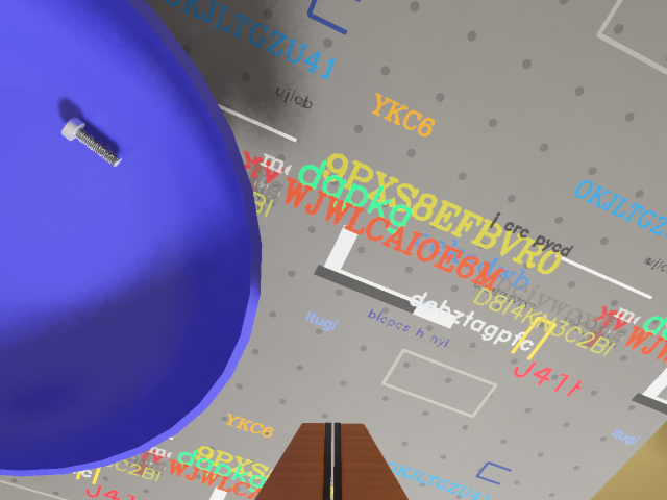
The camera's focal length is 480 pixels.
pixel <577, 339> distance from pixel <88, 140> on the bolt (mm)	206
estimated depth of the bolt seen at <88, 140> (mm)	163
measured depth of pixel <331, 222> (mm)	185
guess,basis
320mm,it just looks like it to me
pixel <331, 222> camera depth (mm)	185
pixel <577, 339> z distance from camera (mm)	206
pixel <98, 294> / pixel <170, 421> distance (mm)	62
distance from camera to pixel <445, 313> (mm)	201
